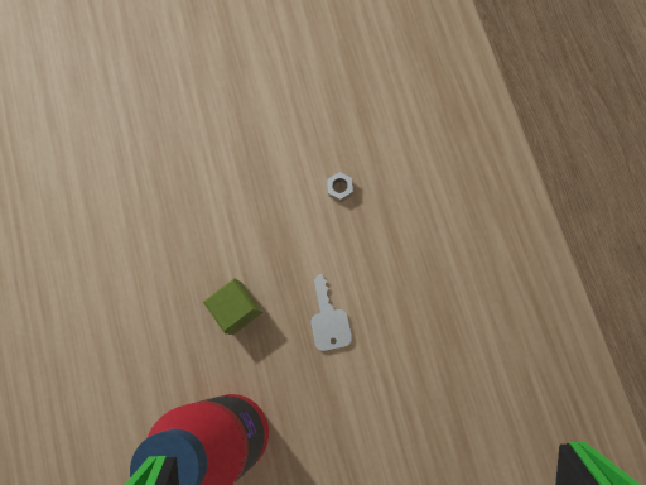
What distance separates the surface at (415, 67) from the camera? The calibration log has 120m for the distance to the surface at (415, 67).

That 120m doesn't fit this picture. I'd estimate 0.396m.

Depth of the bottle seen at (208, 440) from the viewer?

0.264m

